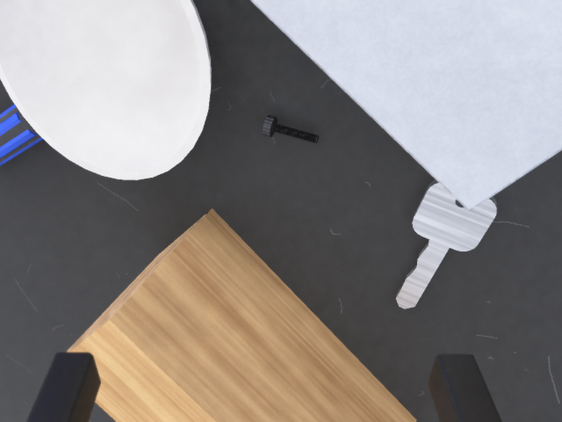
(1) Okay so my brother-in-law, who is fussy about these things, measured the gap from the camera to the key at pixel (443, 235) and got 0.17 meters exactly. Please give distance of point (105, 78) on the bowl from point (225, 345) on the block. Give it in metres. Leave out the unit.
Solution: 0.108
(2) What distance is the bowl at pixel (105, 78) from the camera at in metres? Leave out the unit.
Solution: 0.185
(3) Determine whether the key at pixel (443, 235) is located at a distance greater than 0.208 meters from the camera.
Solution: no
